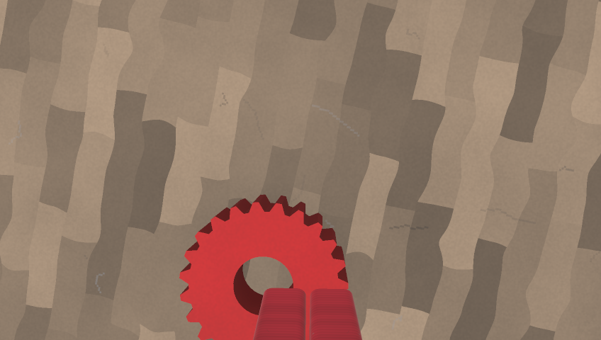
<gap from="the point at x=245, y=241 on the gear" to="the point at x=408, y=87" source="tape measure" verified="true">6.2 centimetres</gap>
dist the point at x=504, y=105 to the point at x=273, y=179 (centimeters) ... 6.8
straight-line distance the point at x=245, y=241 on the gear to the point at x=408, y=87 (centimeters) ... 6.2
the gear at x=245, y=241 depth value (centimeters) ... 13.8
